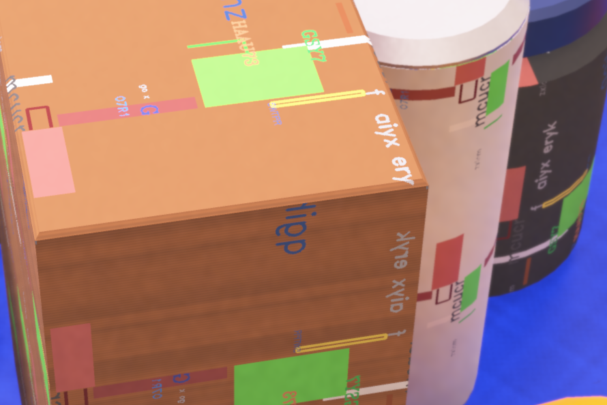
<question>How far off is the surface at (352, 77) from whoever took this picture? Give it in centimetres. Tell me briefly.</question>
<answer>Maybe 28.3 centimeters.</answer>
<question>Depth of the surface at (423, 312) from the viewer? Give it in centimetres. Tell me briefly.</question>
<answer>Roughly 45.5 centimeters from the viewpoint.</answer>
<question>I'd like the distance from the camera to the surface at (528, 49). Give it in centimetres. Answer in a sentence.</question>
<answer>It's 46.5 centimeters away.</answer>
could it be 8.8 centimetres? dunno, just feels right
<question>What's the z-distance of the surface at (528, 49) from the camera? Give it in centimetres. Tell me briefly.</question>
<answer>46.5 centimeters.</answer>
